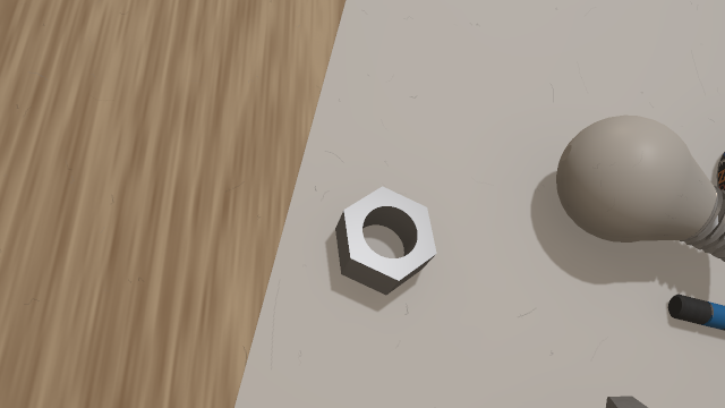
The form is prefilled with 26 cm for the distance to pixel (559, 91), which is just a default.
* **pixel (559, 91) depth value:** 27.9 cm.
